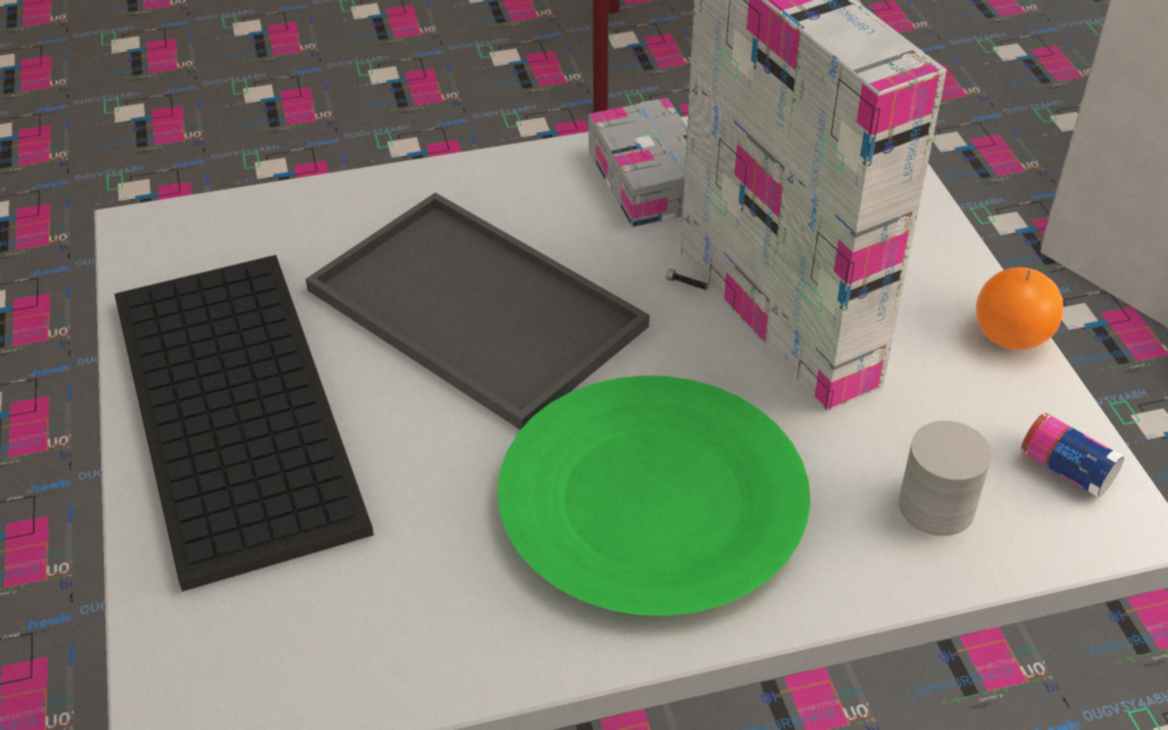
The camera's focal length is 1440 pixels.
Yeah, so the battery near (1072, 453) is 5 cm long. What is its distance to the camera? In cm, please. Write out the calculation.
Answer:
True size: about 5.0 cm (given)
Opposite edges: (1029, 428), (1114, 478)
Apparent size = sqrt((1114 - 1029)^2 + (478 - 428)^2) = 99 px
Distance from the camera = focal length * true size / apparent size = 1440 * 5.0 / 99 = 72.7 cm
